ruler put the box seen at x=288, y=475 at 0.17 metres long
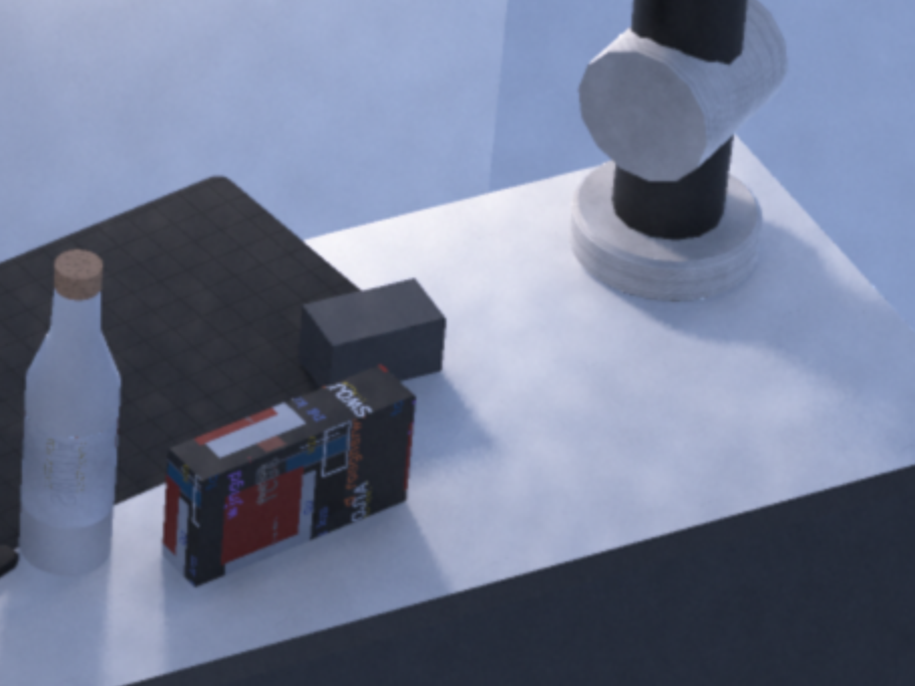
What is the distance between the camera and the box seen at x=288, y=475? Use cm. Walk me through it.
Actual span = 17.0 cm (given)
Opposite edges: (163, 525), (413, 425)
Span in the image = √((413 − 163)² + (525 − 425)²) = 269 px
Focal length ≈ 5670 px
Depth = focal length × actual span ÷ span in the image = 5670 × 17.0 ÷ 269 = 358.3 cm
